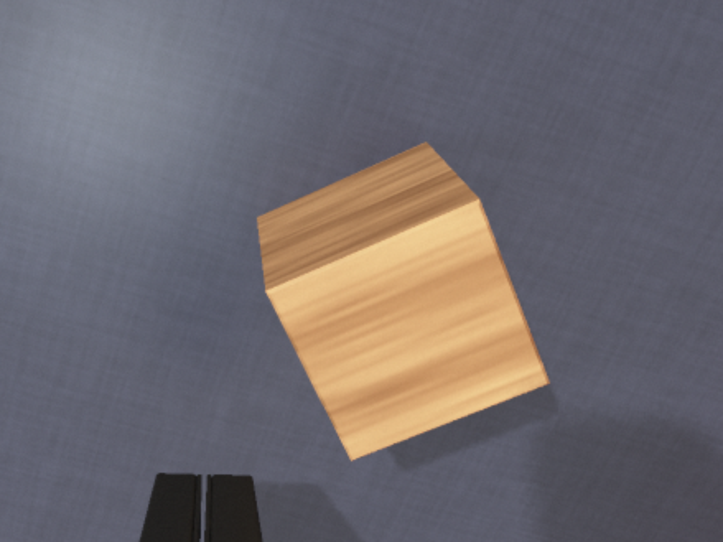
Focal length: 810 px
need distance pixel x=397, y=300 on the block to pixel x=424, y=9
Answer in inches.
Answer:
2.1
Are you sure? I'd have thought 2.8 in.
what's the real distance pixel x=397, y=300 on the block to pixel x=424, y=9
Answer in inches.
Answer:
2.1
